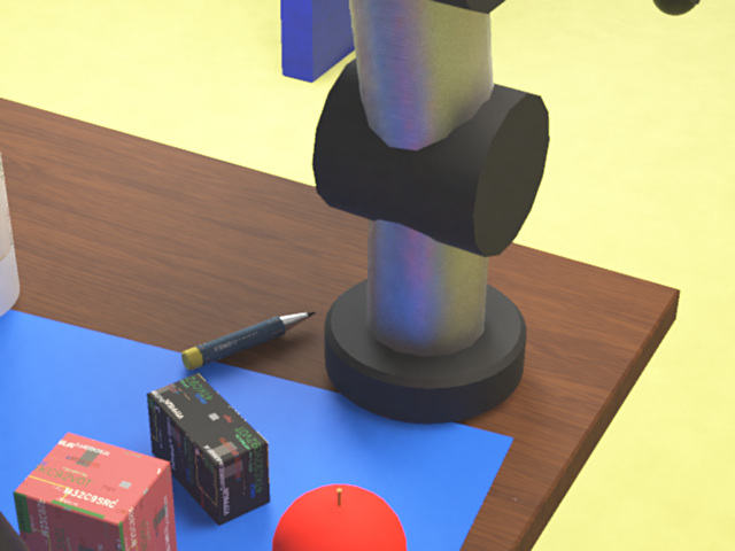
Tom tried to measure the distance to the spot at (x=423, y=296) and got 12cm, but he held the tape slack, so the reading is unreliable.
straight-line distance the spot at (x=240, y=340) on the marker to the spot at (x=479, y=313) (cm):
16.1
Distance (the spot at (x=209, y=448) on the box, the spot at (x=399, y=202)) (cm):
17.6
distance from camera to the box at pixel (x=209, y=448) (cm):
82.5
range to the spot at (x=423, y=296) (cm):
89.2
